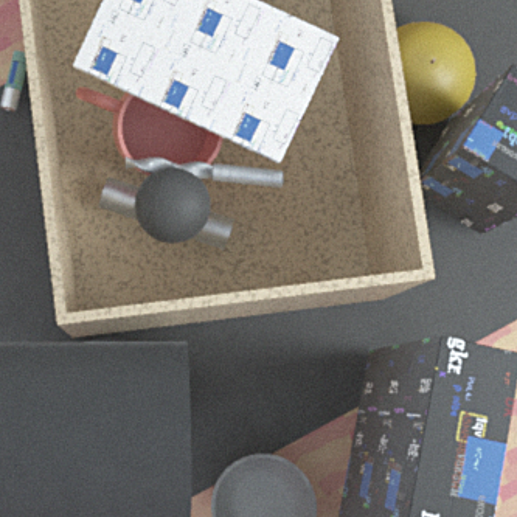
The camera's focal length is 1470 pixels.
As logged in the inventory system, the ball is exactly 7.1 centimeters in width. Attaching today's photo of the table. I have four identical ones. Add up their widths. It works out to 28.4 centimeters.
